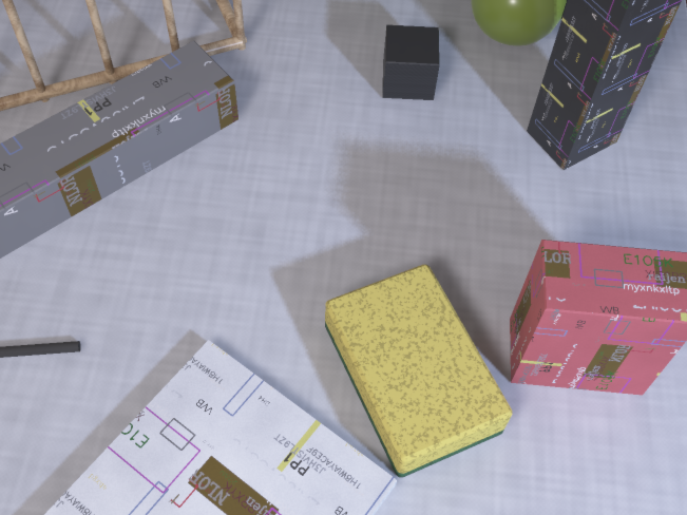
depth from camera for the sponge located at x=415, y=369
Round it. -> The sponge located at x=415, y=369 is at a depth of 18 inches.
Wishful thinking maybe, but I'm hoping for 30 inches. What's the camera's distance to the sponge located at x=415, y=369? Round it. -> The depth at the sponge located at x=415, y=369 is 18 inches.
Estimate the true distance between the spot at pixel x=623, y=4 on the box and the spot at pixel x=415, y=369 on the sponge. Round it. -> Measured in 3D, the distance from the spot at pixel x=623, y=4 on the box to the spot at pixel x=415, y=369 on the sponge is 8 inches.
